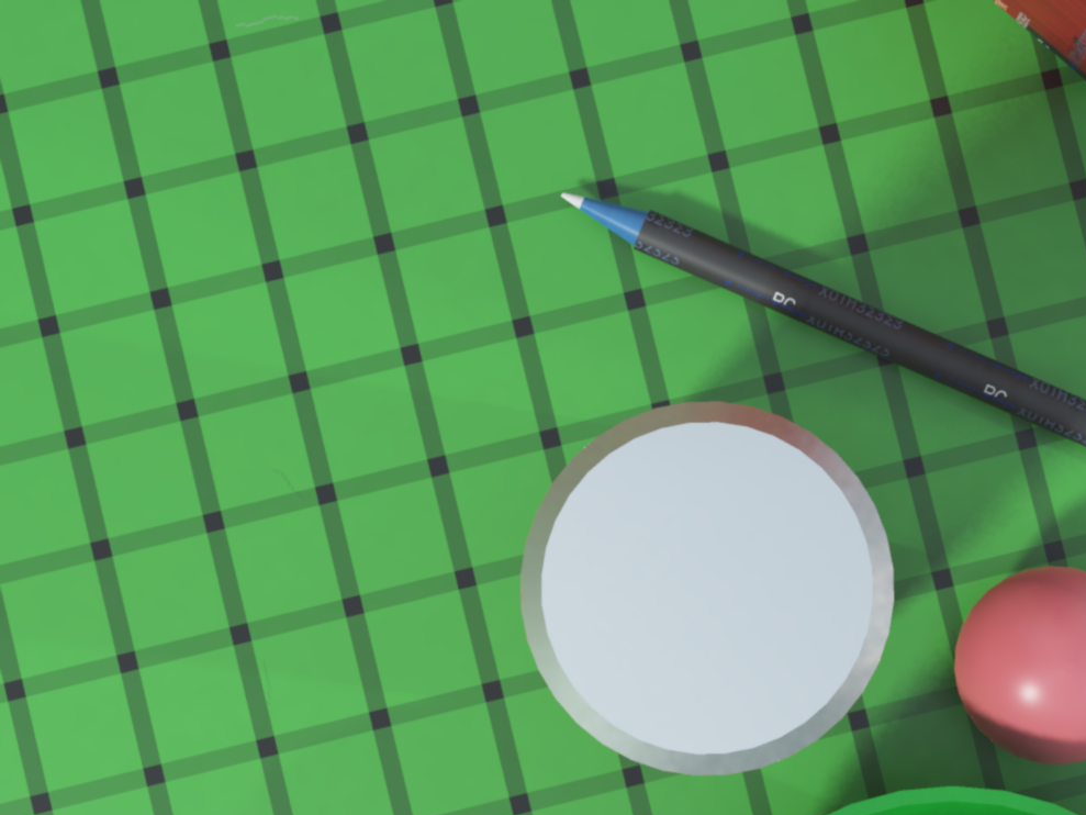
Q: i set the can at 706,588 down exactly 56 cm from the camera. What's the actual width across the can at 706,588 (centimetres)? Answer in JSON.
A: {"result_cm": 8.8}
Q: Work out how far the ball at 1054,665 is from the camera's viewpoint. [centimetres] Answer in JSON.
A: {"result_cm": 66.5}
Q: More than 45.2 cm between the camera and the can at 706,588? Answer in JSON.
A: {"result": true}
